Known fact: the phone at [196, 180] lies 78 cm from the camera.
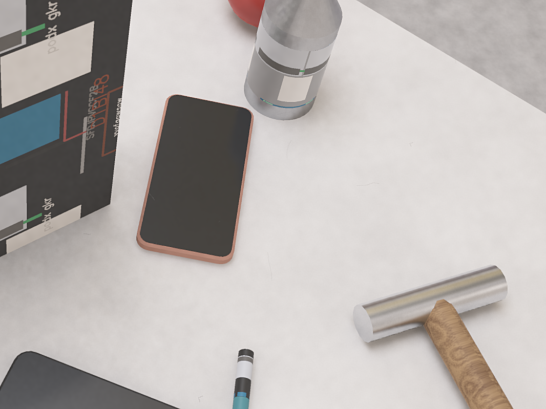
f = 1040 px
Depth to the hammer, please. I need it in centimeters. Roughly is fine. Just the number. 72
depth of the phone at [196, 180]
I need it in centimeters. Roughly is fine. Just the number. 78
